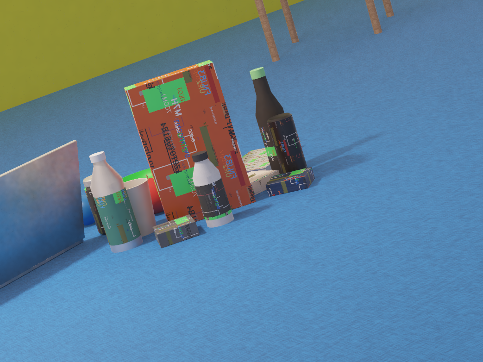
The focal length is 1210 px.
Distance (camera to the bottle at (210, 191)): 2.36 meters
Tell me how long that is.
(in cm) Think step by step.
Distance from the camera = 236.0 cm (your figure)
Endpoints: (198, 152), (221, 225)
Apparent size = √((221 - 198)² + (225 - 152)²) = 77 px
Actual size = distance from the camera × apparent size / focal length = 236.0 × 77 / 1210 = 15.0 cm
